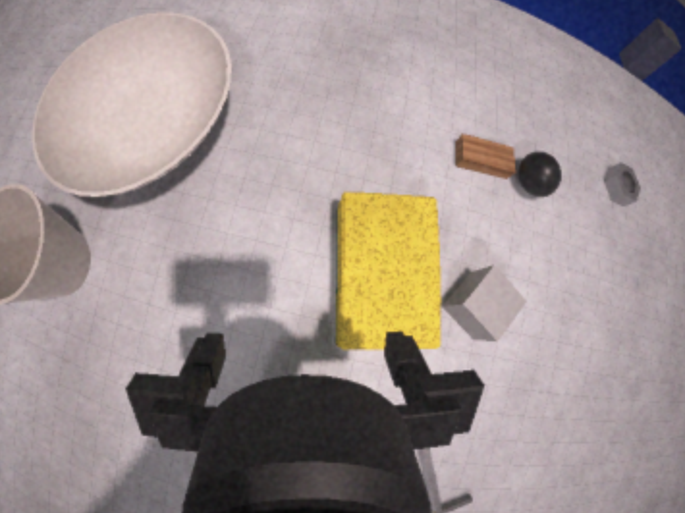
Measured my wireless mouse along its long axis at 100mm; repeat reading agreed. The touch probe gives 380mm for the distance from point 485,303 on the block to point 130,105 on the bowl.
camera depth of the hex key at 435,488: 270mm
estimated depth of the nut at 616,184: 343mm
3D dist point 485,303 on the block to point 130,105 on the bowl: 380mm
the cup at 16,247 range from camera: 231mm
